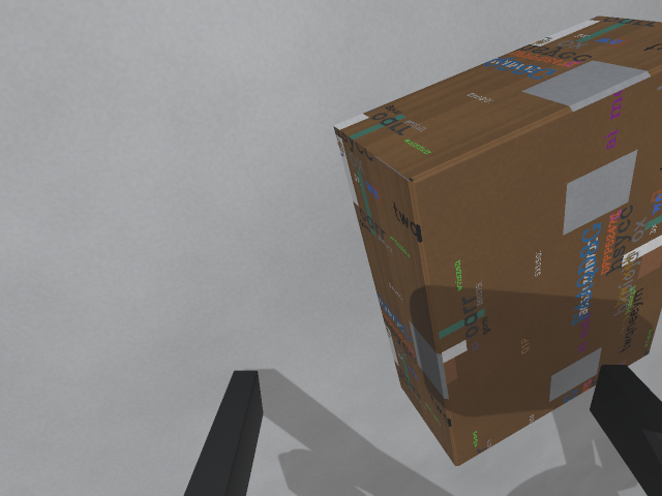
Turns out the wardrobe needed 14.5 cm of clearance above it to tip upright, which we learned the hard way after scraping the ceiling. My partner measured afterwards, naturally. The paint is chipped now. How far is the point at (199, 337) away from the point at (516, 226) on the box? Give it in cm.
7.4
